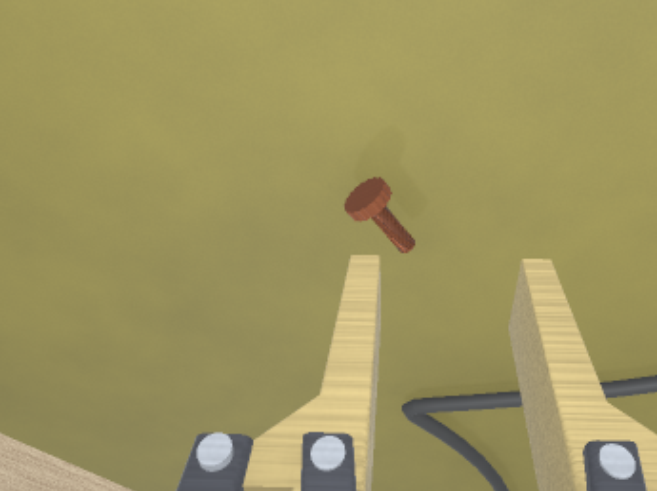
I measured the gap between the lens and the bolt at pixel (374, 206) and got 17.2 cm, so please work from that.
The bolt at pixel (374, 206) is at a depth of 17.2 cm.
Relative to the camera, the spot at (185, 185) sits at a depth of 19.8 cm.
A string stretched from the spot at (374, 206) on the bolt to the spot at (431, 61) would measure 4.8 cm.
